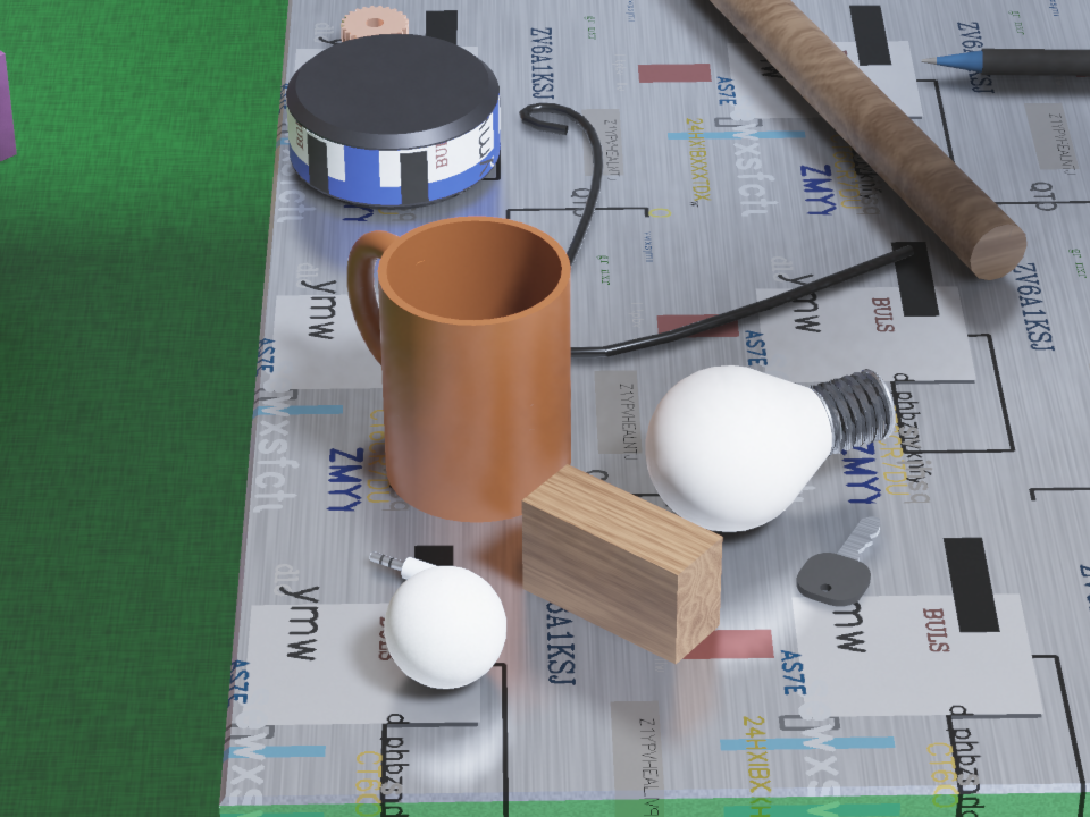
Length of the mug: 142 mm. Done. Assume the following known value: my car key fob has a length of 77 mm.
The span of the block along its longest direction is 97 mm.
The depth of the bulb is 1528 mm.
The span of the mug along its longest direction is 142 mm.
